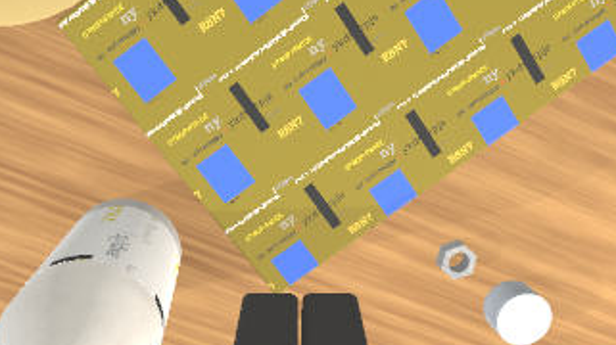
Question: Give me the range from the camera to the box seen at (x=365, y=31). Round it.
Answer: The camera is 25 cm from the box seen at (x=365, y=31).

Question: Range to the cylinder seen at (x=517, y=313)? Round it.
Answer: The cylinder seen at (x=517, y=313) sits about 36 cm away.

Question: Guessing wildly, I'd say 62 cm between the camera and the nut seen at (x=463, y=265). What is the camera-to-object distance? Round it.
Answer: That's 36 cm.

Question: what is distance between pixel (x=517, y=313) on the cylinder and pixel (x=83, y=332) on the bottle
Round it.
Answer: I'd say 25 cm.

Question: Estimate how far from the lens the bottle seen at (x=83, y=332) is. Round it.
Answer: Close to 21 cm.

